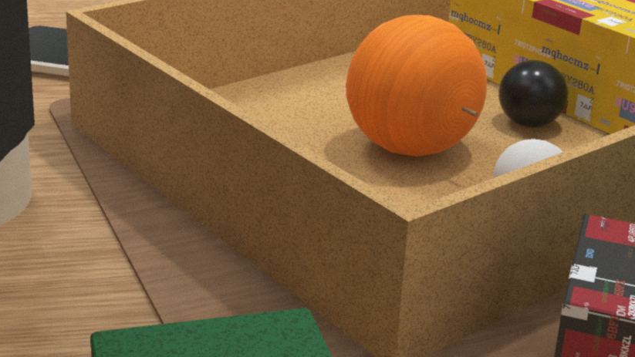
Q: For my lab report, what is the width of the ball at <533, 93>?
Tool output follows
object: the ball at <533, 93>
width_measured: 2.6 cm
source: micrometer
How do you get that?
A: True span ~ 2.6 cm (as stated)
So the width is 2.6 cm.
